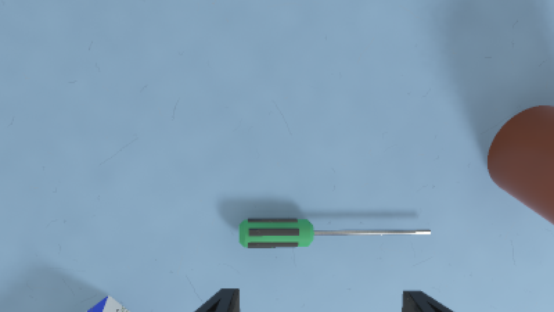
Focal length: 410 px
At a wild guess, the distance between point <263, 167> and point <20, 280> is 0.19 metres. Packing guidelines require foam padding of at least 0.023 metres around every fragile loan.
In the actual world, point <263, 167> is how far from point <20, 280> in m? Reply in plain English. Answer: Roughly 0.165 metres in a straight line.
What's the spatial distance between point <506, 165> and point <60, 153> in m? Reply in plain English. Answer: It's about 0.253 metres.
